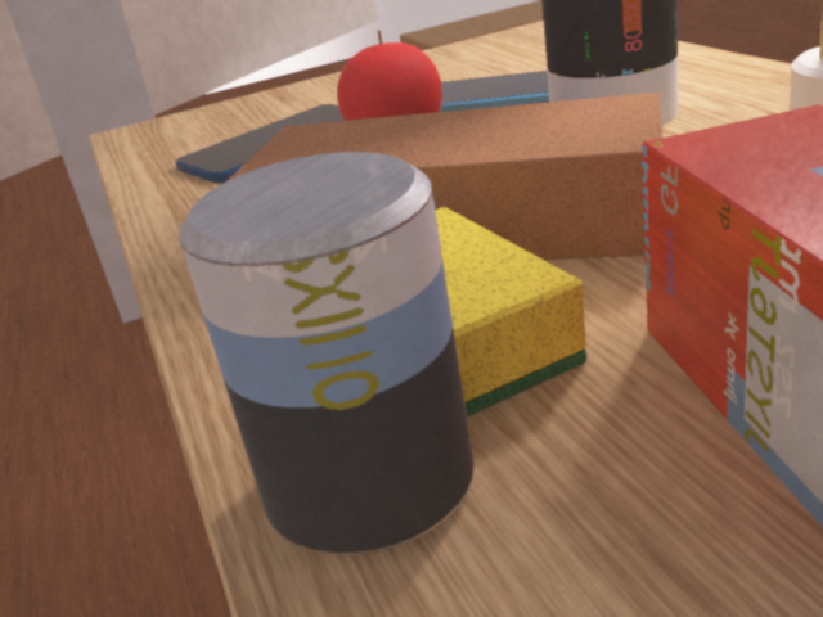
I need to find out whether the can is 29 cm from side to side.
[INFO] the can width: 6.9 cm
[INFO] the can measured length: 12.5 cm
